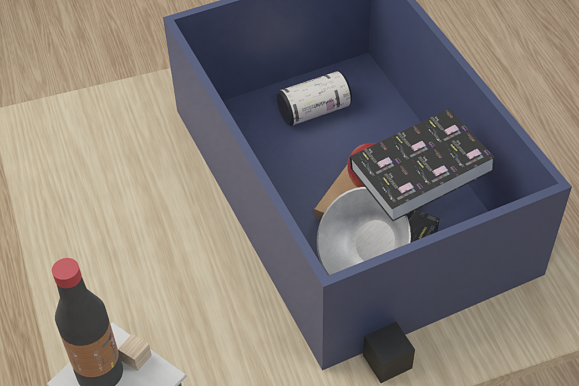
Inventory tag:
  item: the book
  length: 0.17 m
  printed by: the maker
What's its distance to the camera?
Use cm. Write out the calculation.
Actual size ≈ 17.0 cm, as given
Edge pixels: (368, 190), (475, 137)
Apparent size = sqrt((475 - 368)^2 + (190 - 137)^2) = 119 px
Focal length ≈ 1010 px
Distance from the camera = focal length * actual size / apparent size = 1010 * 17.0 / 119 = 144.3 cm
